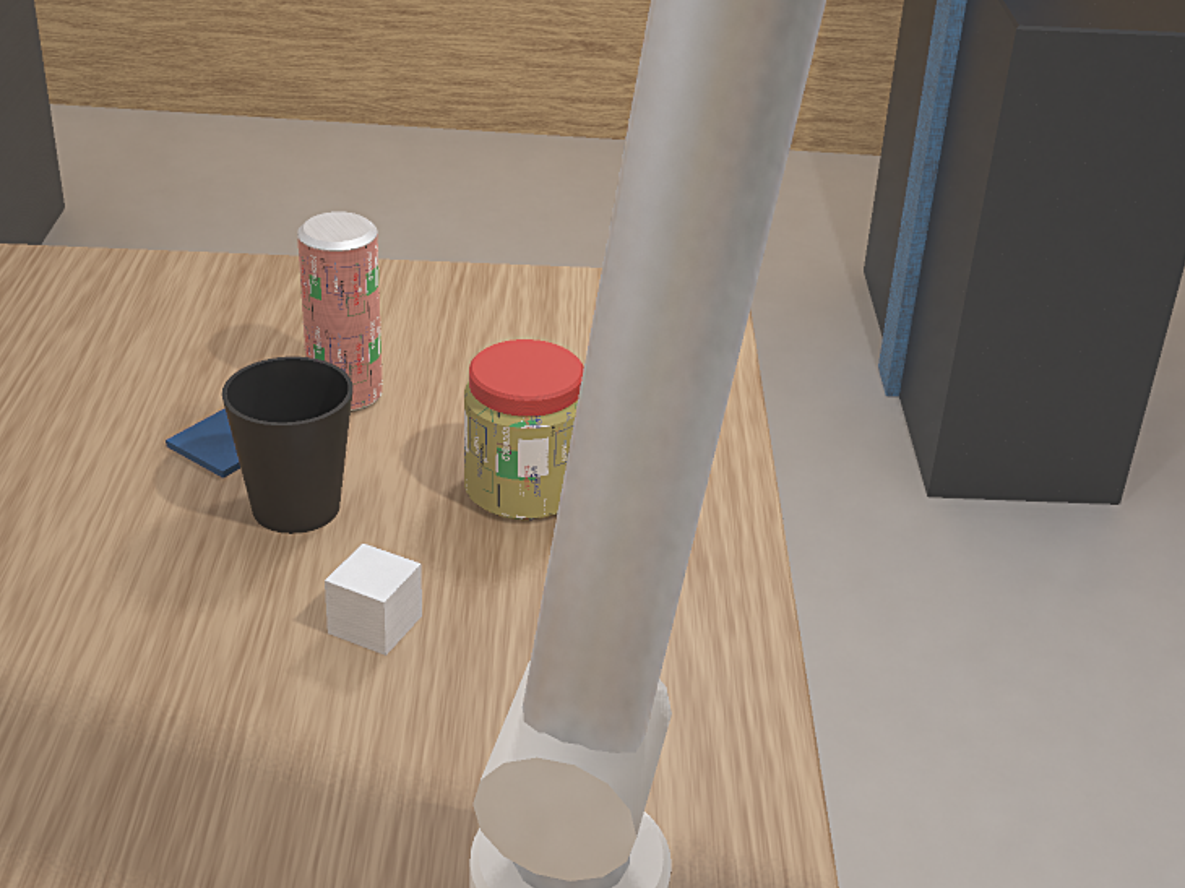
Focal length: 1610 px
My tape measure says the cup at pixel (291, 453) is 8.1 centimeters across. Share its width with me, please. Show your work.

Physical span ≈ 8.1 cm (as stated)
Answer: 8.1 cm
